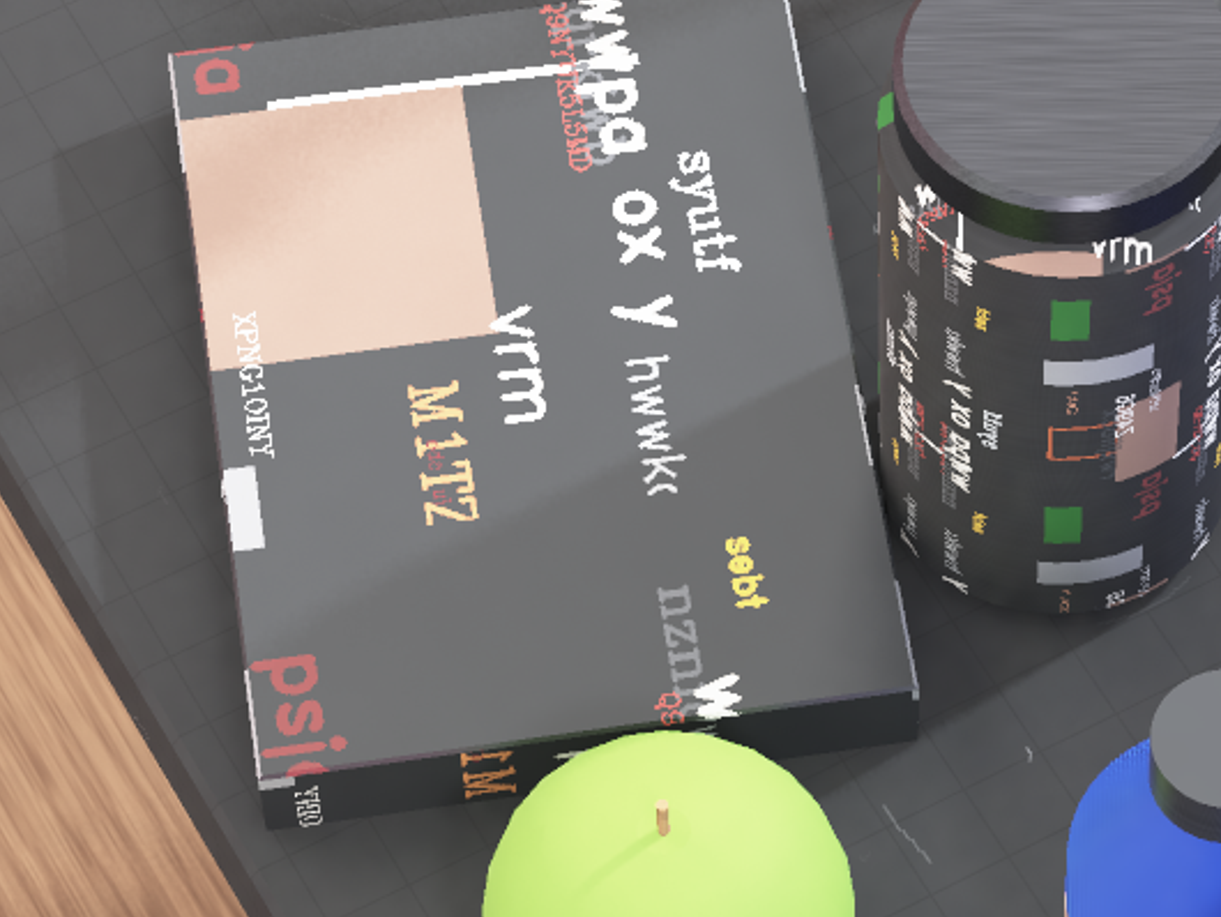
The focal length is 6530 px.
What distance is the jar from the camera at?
1.28 m.

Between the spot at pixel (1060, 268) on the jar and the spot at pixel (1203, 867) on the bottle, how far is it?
0.13 m.

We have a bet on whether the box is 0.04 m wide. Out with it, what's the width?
0.14 m.

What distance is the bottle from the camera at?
1.22 m.

